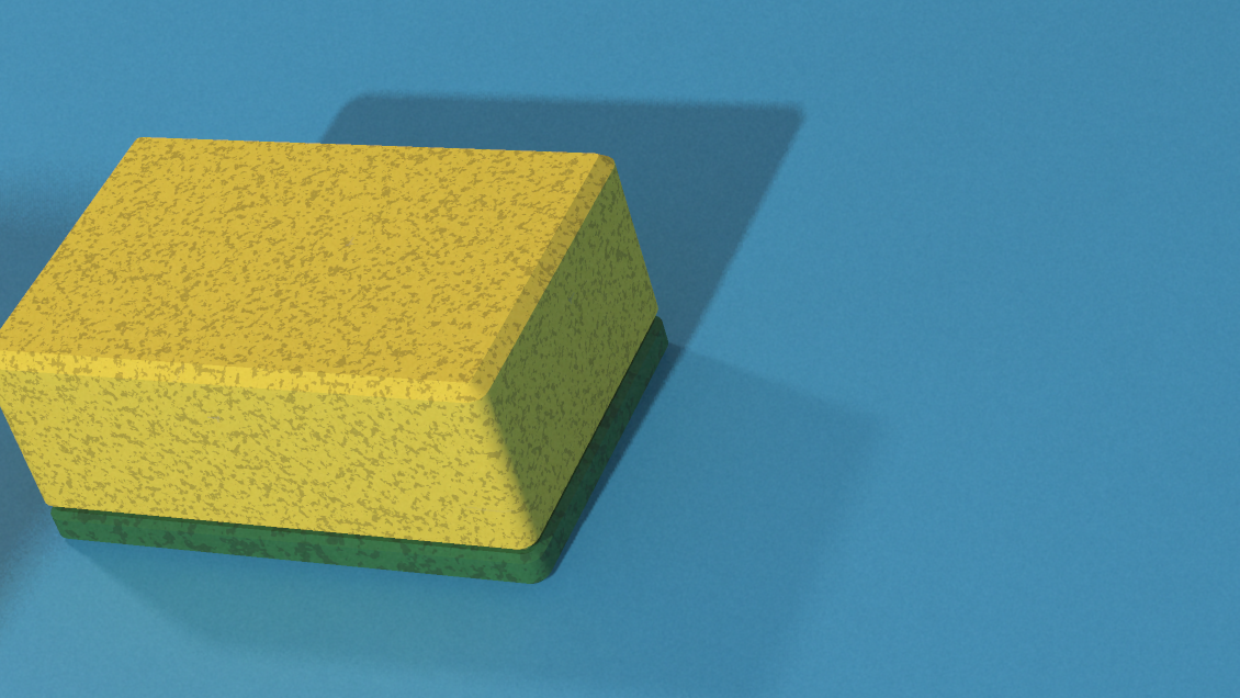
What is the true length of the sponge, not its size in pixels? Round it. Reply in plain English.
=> The longest visible dimension of the sponge is 10 centimeters.
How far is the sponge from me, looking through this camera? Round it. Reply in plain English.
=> In camera coordinates, the sponge has a depth of 48 centimeters.
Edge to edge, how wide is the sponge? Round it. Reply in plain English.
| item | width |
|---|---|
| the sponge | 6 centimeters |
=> Width-wise, the sponge comes in at 6 centimeters.
